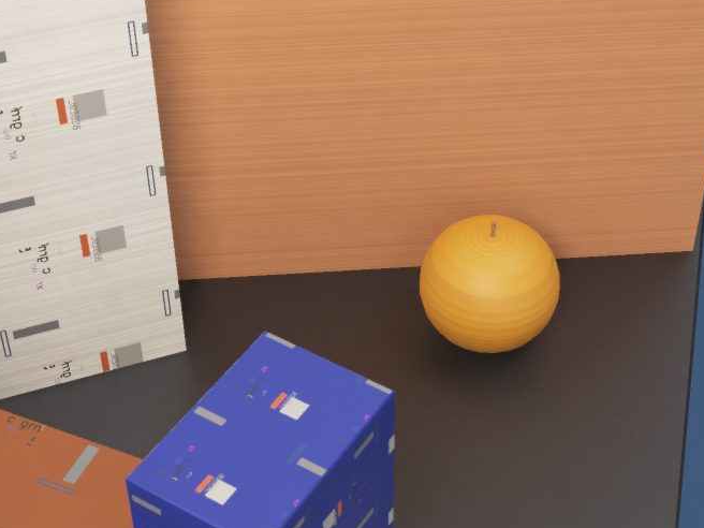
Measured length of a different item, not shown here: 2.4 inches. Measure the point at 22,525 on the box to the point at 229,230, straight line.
10.1 inches

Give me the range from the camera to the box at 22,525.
28.6 inches

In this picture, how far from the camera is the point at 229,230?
36.4 inches

